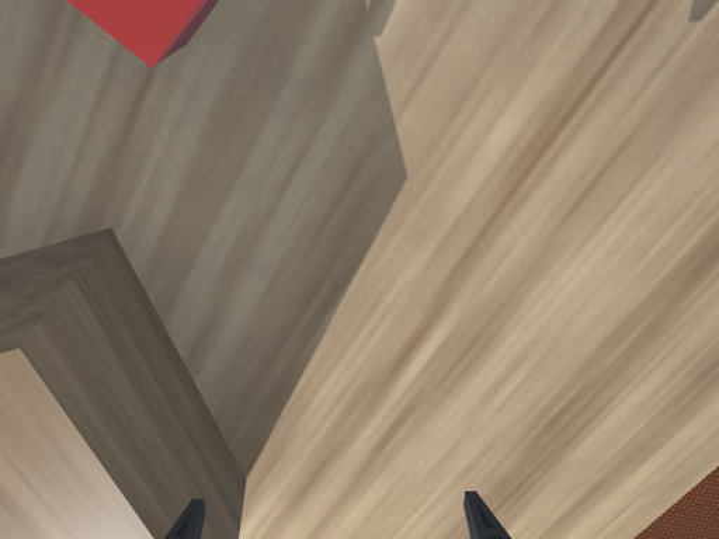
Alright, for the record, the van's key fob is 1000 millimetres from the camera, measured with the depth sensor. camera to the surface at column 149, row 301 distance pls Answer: 155 millimetres
